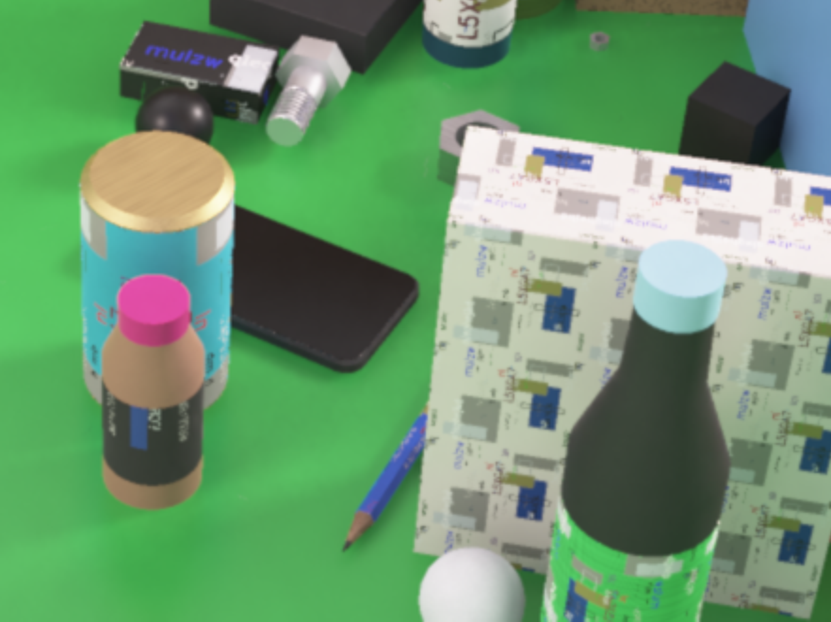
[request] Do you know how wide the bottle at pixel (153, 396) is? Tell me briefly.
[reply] I'd put it at 42 mm.
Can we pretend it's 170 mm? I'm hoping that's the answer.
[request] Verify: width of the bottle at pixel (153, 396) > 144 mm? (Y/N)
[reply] N
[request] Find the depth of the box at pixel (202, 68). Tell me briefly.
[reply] Approximately 1331 mm.
